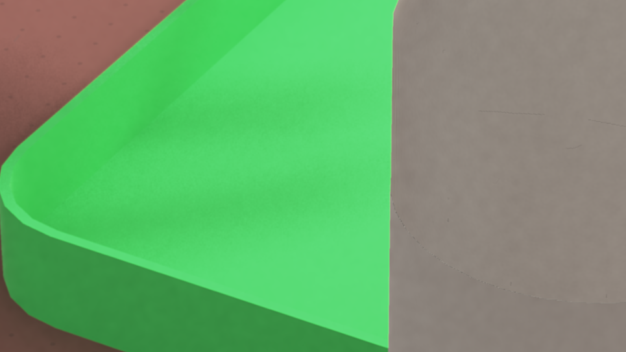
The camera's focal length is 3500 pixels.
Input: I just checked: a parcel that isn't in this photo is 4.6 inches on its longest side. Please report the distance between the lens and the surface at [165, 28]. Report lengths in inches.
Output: 37.5 inches
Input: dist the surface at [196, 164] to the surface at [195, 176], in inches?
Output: 0.2 inches
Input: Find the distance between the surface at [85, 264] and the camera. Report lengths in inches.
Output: 34.2 inches
